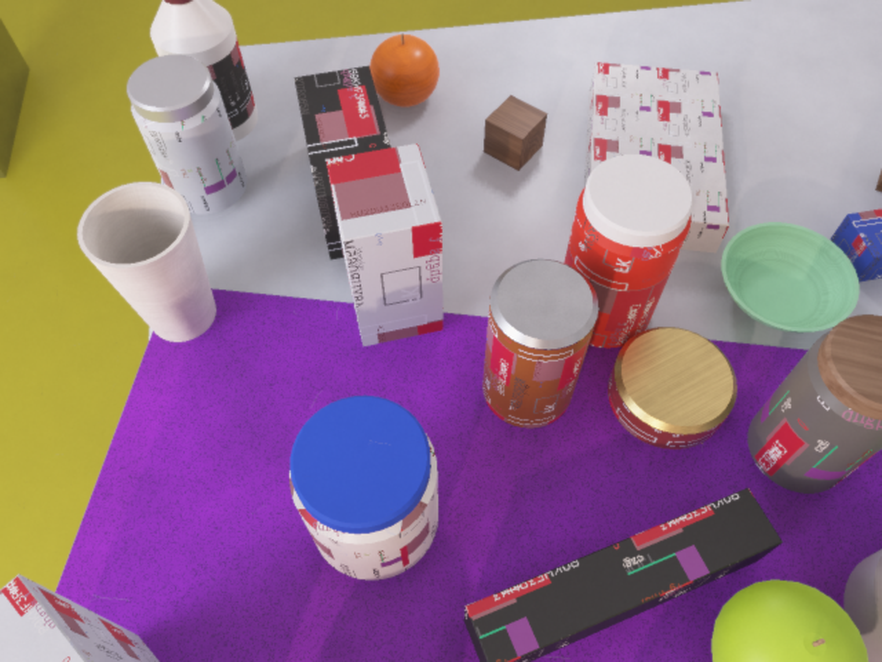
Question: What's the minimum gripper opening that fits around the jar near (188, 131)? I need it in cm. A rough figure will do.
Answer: ~6 centimeters.

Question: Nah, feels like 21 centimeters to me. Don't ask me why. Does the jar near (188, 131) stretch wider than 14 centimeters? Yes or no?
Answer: No.

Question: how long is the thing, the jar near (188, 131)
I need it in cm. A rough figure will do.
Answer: ~13 centimeters.

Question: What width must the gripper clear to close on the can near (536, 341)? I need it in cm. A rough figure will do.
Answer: ~6 centimeters.

